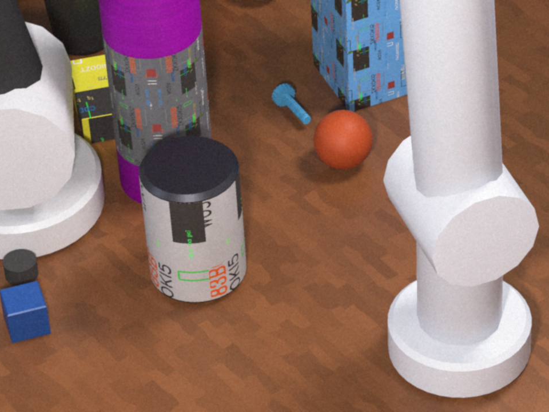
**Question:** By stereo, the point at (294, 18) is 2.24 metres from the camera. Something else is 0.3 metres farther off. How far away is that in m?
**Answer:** 2.54

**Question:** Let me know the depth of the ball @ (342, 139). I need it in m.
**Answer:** 2.04

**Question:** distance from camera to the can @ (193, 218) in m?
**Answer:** 1.9

